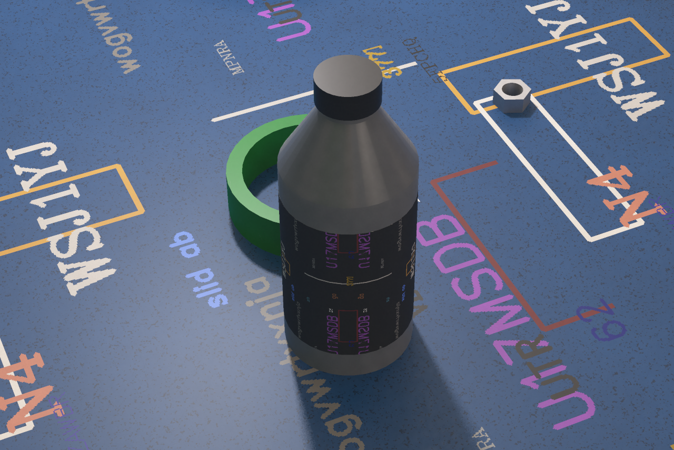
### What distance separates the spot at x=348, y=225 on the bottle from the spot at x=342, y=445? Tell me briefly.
Estimated: 10.9 cm.

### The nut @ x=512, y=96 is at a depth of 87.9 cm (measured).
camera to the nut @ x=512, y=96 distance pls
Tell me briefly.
87.9 cm.

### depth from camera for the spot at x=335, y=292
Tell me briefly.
Depth: 69.6 cm.

